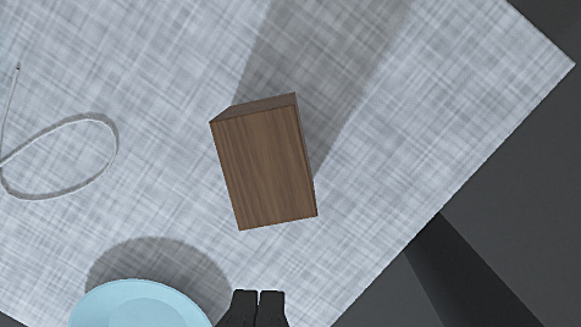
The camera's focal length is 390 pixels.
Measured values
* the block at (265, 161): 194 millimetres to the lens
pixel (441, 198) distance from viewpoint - 266 millimetres
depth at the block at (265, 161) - 194 millimetres
